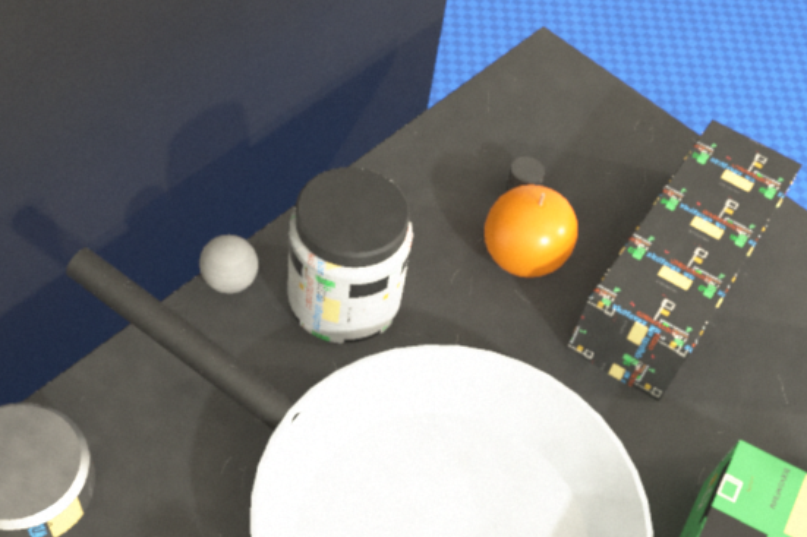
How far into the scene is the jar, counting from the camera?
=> 663 mm
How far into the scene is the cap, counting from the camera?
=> 806 mm
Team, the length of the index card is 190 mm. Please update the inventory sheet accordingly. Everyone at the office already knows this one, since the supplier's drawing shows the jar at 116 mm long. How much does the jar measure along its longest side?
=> 116 mm
